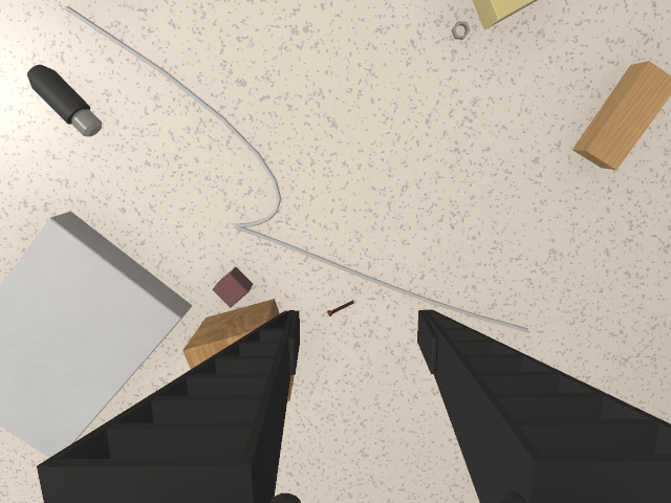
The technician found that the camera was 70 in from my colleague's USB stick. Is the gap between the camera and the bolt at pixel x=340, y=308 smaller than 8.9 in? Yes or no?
no

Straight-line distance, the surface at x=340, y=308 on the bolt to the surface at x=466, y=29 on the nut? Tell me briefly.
Close to 8.2 in.

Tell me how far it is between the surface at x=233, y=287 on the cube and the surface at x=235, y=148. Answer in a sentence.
The distance is about 3.9 in.

